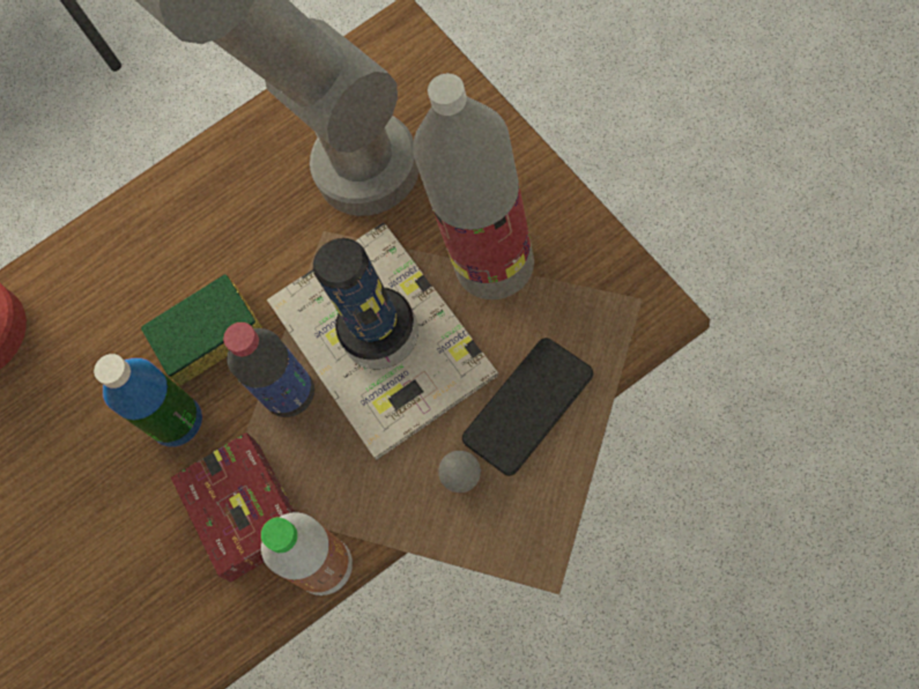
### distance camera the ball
1037 mm

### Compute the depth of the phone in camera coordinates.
1086 mm

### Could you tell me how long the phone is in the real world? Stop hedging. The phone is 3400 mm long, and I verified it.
It looks closer to 145 mm, so I'd double-check that 3400 mm.

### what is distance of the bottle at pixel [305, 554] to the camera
954 mm

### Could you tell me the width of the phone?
69 mm

